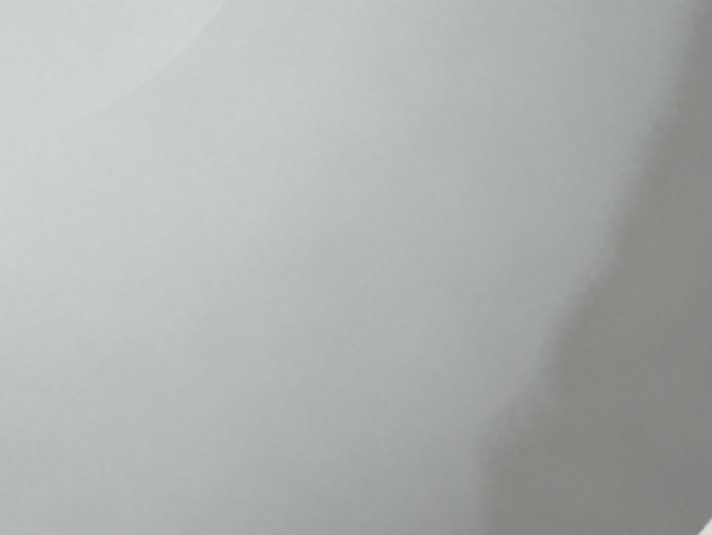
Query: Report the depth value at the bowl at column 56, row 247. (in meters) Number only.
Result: 0.243
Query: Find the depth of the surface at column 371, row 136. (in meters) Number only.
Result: 0.229
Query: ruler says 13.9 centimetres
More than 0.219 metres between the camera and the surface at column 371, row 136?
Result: no
